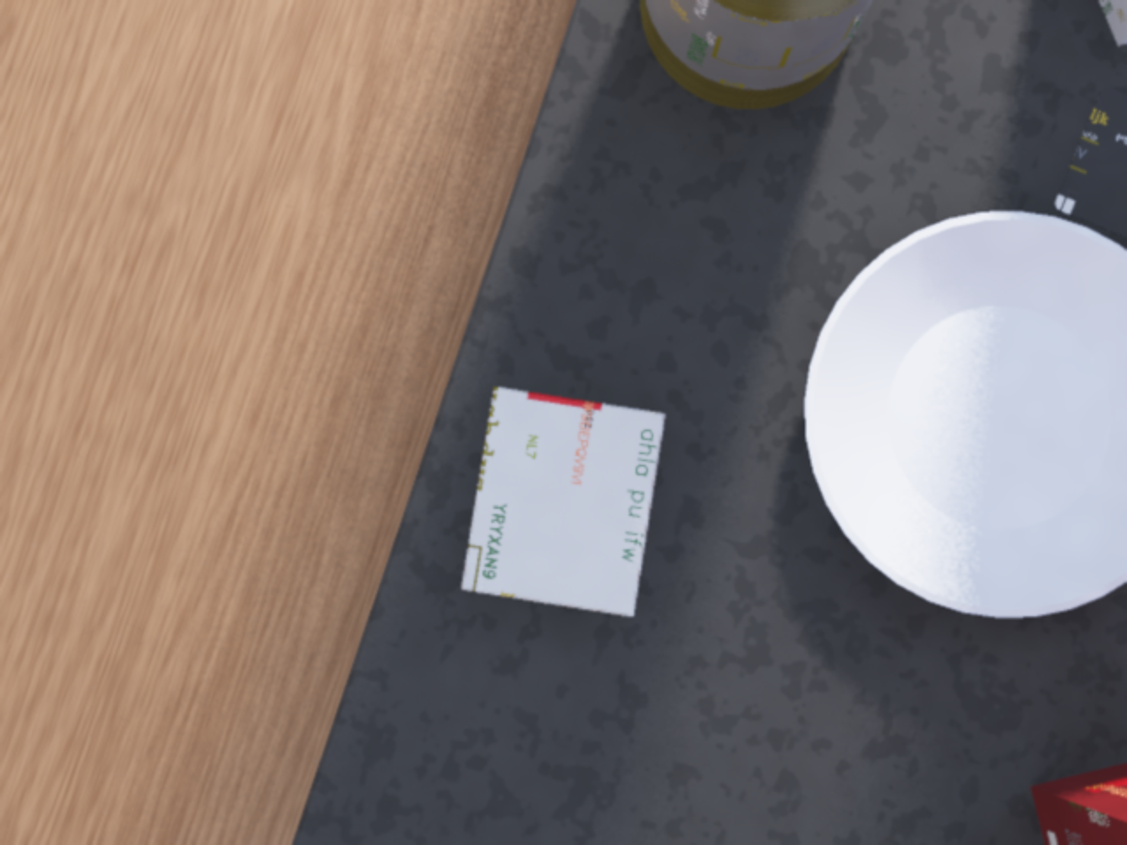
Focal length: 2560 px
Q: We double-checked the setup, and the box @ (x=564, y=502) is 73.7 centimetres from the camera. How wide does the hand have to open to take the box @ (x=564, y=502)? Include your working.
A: Depth = 73.7 cm (your figure)
Endpoints: (477, 487), (648, 515)
Apparent size = √((648 - 477)² + (515 - 487)²) = 173 px
Actual size = depth × apparent size / focal length = 73.7 × 173 / 2560 = 5.0 cm
